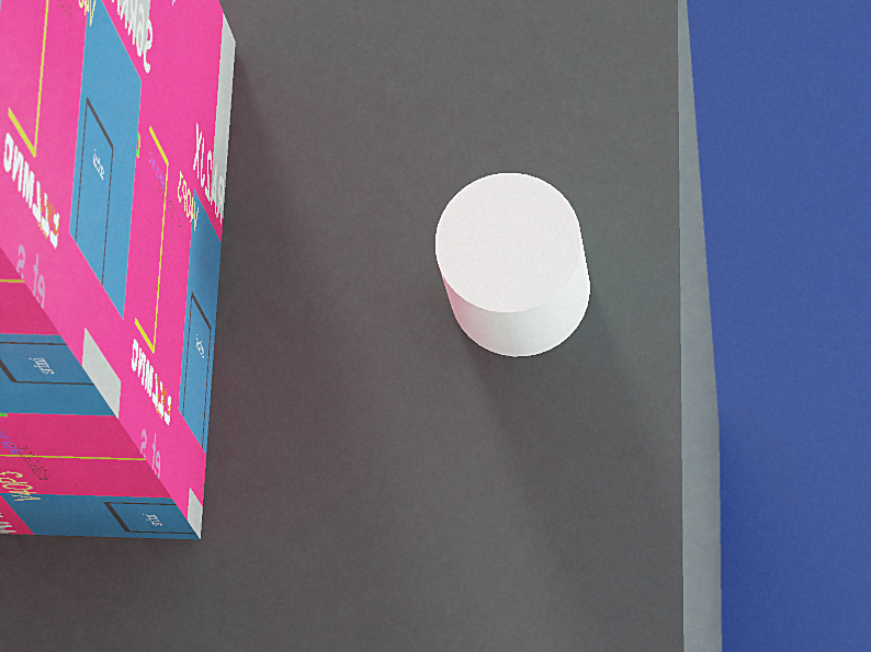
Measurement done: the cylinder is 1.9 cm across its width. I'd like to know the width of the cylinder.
1.9 cm

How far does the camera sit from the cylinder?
around 51 cm

